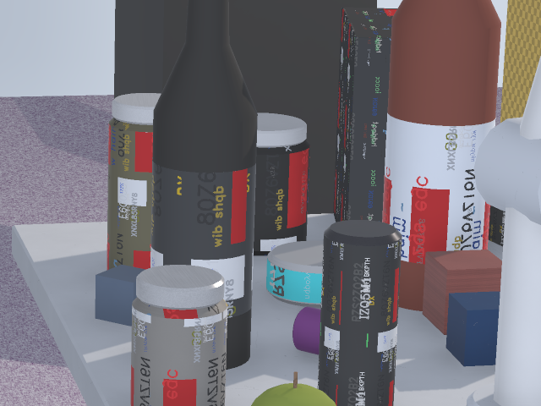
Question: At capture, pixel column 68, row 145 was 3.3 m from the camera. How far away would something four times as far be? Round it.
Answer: 13.2 m.

